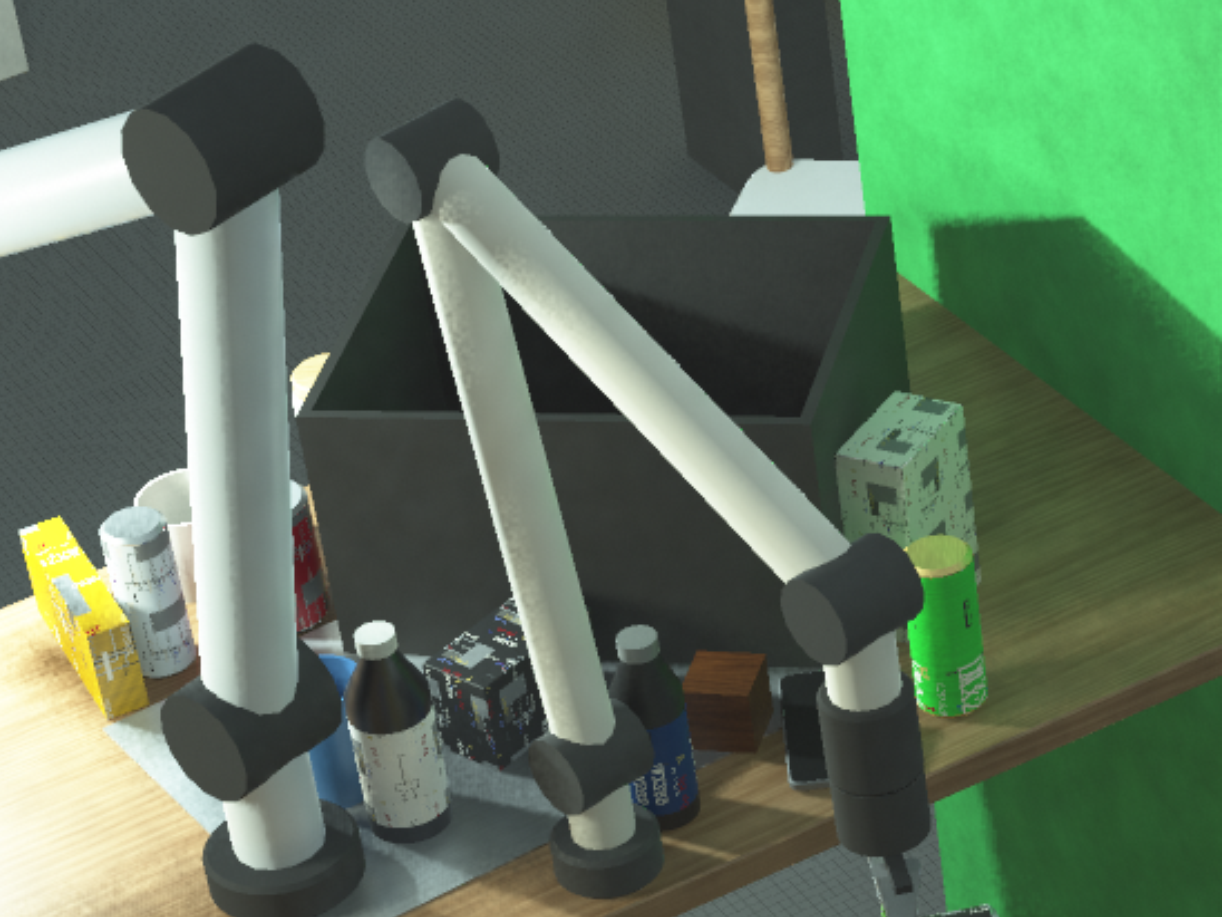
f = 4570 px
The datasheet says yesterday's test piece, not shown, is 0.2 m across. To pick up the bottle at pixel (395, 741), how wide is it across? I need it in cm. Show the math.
Depth ~ 333.4 cm
Edge pixels: (354, 740), (434, 724)
Apparent size = sqrt((434 - 354)**2 + (740 - 724)**2) = 82 px
Physical size = depth * apparent size / focal length = 333.4 * 82 / 4570 = 6.0 cm
